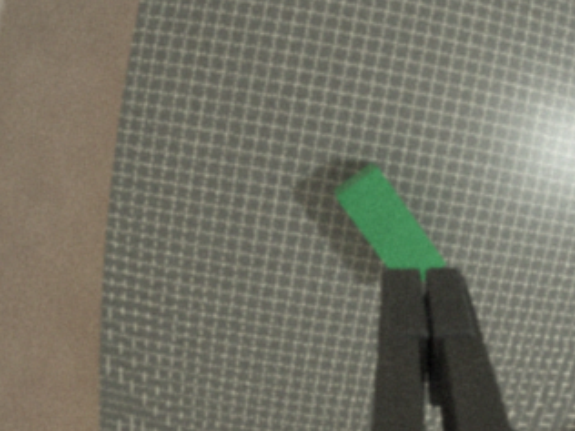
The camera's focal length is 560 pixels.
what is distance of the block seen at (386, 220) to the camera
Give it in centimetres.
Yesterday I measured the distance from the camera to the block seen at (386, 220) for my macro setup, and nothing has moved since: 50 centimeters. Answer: 50 centimeters
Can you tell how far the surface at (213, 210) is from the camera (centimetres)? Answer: 55.3 centimeters
